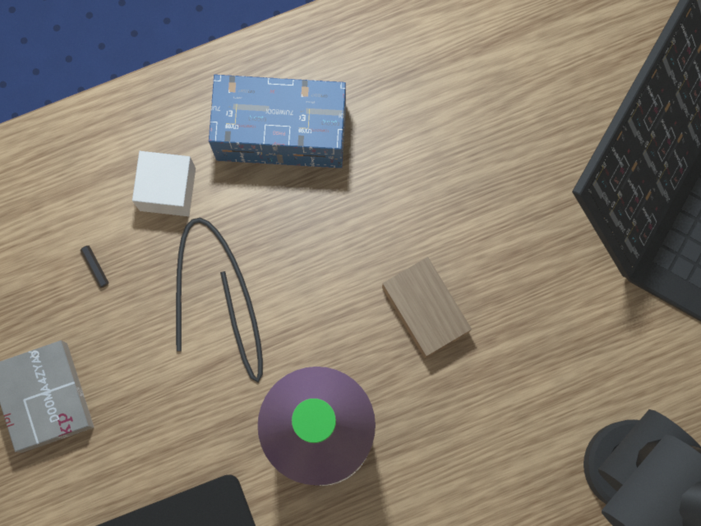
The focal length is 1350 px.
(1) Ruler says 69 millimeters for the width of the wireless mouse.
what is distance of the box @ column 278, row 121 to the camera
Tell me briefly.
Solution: 1209 millimeters or so.
